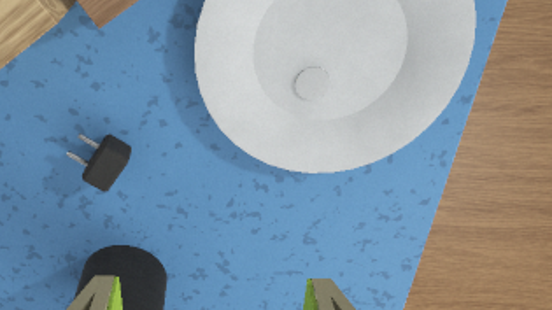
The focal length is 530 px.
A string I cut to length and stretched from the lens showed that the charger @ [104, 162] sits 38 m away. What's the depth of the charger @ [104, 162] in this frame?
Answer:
About 38.5 cm, going by the photo. Is 38 m a typo?
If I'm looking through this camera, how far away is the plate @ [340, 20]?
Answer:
About 37.3 cm.
